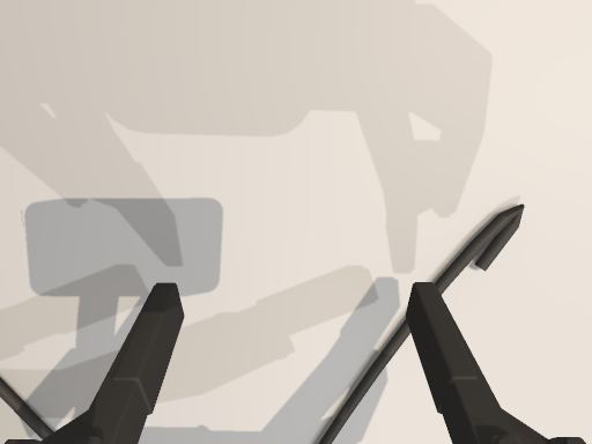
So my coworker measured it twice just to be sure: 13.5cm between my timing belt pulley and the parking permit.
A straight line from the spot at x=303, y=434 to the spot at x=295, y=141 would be 13.3cm long.
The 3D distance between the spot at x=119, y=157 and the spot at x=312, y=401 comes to 13.2cm.
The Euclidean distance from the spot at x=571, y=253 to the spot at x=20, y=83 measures 21.9cm.
